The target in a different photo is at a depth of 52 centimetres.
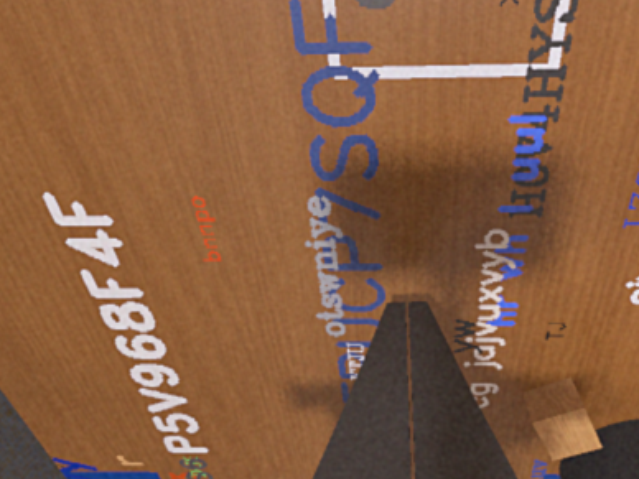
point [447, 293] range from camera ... 15.1 centimetres
